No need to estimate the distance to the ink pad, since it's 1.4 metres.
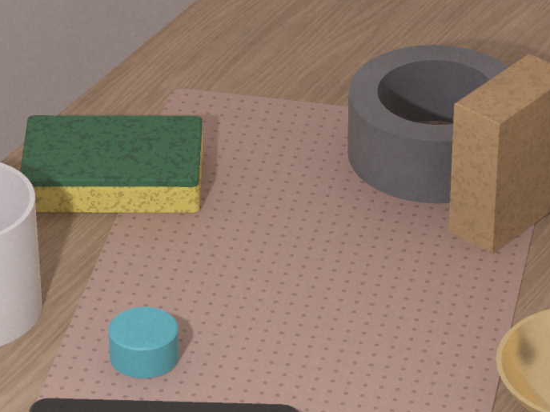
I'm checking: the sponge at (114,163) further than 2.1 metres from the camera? Nope
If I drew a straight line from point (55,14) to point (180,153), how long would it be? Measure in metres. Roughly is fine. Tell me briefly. Around 0.5 metres.
